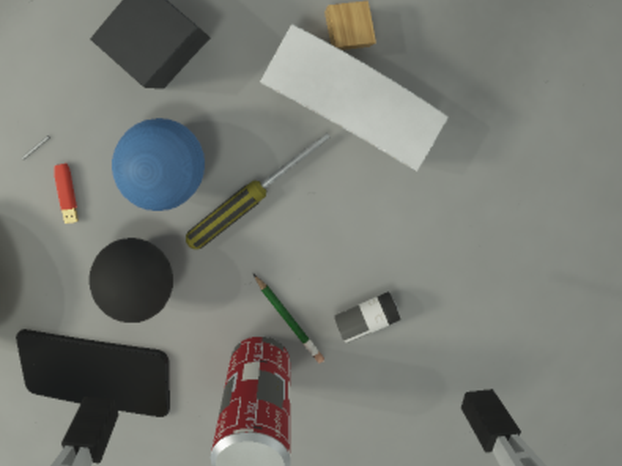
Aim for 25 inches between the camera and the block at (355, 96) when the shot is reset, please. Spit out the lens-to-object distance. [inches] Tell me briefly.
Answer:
The camera depth at the block at (355, 96) is 11.4 inches.
